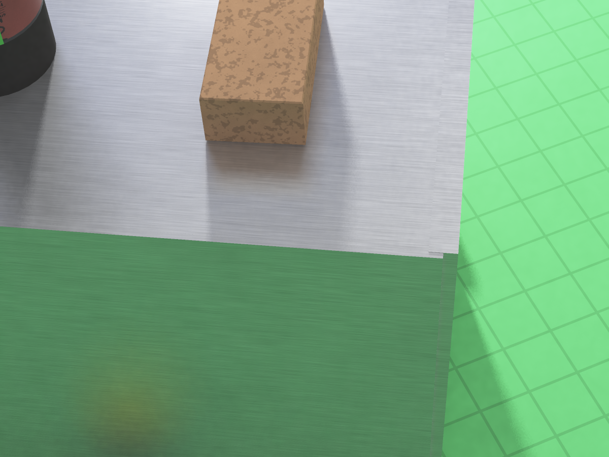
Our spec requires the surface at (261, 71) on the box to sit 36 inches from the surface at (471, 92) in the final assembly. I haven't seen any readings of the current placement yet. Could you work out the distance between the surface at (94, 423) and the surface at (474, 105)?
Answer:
20.1 inches
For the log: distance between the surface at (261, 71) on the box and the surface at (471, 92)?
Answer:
20.9 inches
